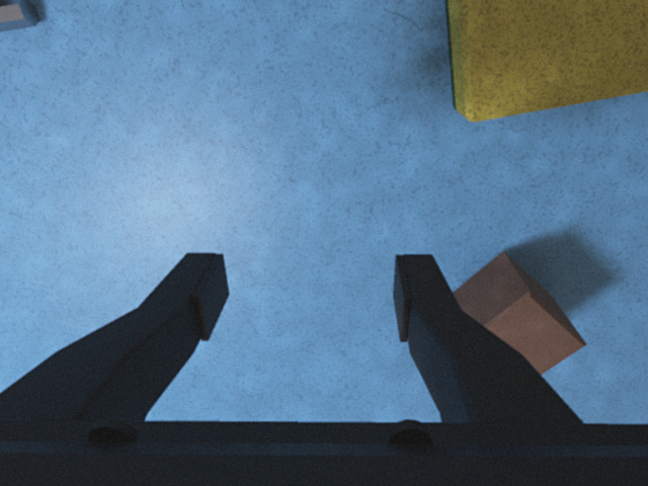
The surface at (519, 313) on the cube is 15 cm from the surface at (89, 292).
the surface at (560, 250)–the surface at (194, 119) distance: 12.4 cm
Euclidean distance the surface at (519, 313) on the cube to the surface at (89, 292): 15 cm
